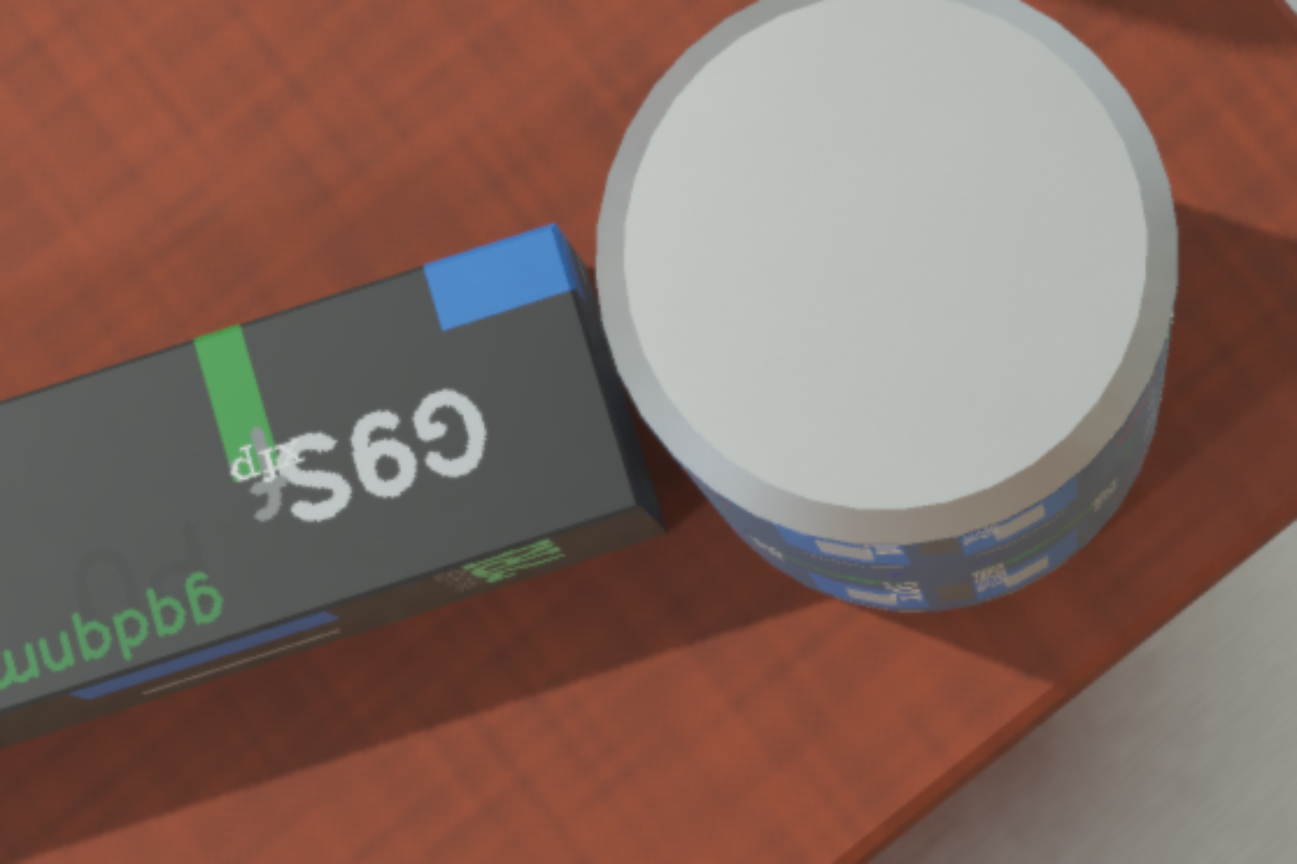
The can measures 0.073m across.
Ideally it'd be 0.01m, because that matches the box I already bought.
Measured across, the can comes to 0.073m.
